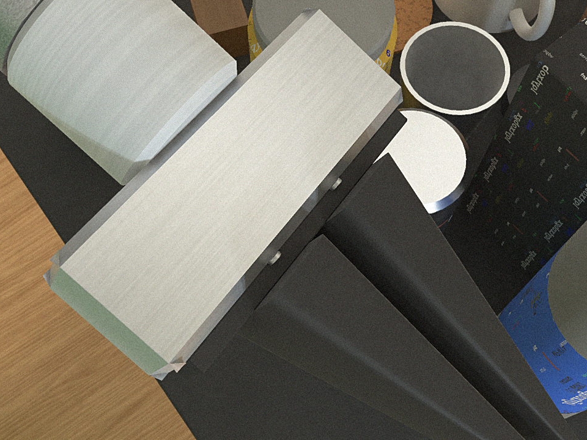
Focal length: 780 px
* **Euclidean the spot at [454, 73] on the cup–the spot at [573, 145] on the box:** 17 cm
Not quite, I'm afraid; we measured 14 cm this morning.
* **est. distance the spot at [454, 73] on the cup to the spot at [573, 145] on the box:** 14 cm
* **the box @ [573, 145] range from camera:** 34 cm
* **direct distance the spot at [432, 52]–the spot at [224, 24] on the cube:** 13 cm
